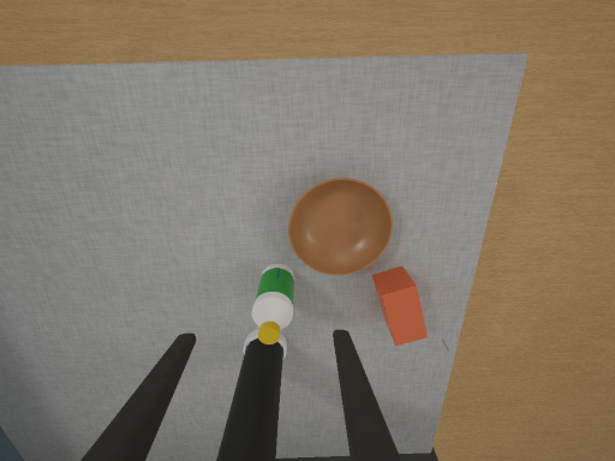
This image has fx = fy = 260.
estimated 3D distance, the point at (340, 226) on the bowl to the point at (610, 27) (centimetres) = 155.2
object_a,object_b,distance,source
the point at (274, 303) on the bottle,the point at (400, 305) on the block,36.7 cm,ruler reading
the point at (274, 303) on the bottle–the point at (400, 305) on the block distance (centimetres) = 36.7
